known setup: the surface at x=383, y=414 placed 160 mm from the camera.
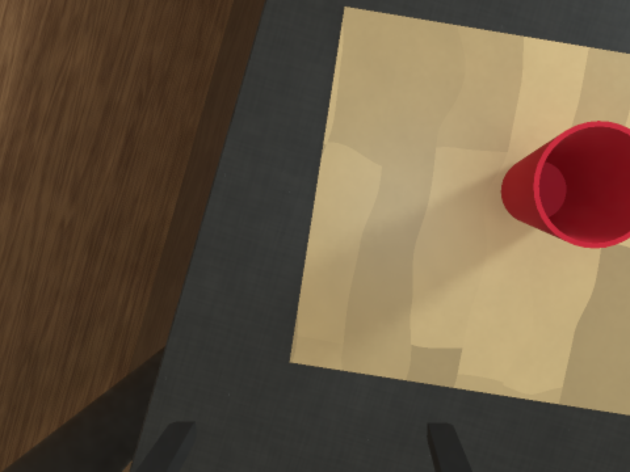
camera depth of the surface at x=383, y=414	160 mm
